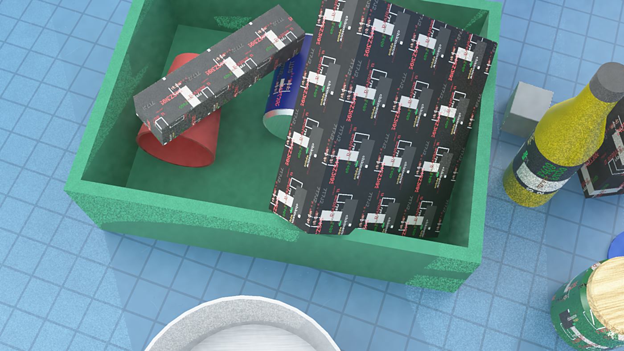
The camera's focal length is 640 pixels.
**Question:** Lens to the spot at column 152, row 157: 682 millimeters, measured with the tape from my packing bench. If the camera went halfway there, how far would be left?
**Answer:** 341 millimeters

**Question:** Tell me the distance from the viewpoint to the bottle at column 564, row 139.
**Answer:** About 541 millimeters

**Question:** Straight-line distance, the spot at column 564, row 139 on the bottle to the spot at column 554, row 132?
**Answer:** About 10 millimeters

